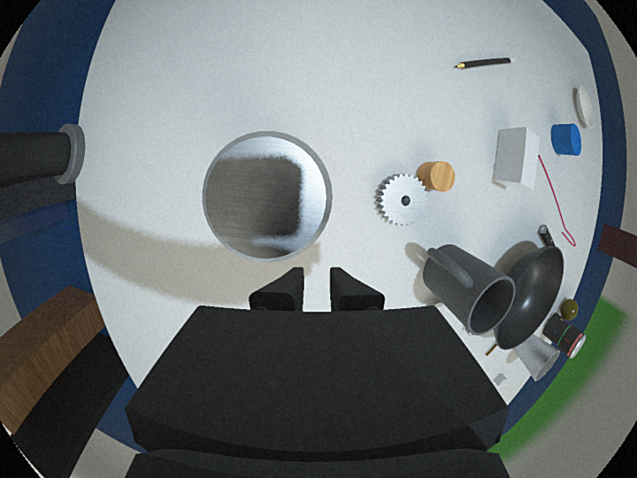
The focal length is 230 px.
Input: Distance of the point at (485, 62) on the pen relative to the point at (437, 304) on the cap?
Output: 33.1 centimetres.
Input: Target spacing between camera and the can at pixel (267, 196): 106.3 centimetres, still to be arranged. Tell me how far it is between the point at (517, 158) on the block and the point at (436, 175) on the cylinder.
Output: 12.5 centimetres.
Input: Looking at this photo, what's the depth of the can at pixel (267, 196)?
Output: 11.5 centimetres.
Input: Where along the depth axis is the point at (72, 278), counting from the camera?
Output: 91 centimetres.
